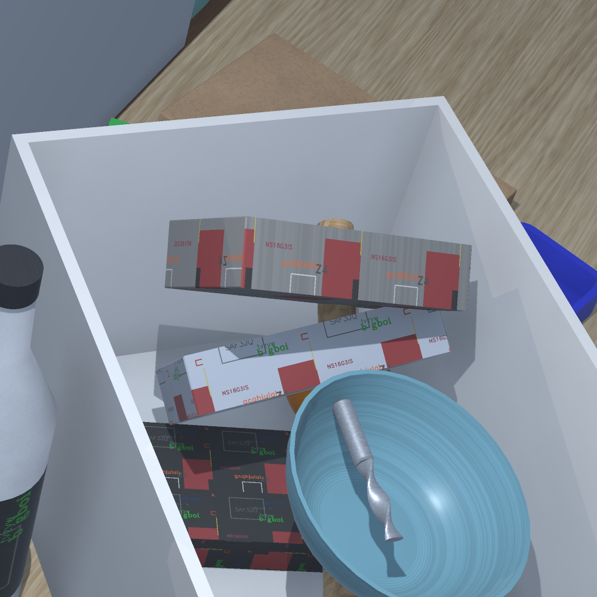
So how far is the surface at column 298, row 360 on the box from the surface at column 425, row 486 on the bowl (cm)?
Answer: 11.2 centimetres
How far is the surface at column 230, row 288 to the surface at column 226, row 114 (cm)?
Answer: 41.6 centimetres
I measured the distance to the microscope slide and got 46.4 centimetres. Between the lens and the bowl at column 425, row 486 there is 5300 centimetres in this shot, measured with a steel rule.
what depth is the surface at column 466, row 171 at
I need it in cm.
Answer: 127.9 centimetres
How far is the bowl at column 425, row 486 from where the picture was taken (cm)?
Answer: It looks closer to 122.6 centimetres, so I'd double-check that 5300 centimetres.
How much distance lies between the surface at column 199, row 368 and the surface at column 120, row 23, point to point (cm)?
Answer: 130.3 centimetres
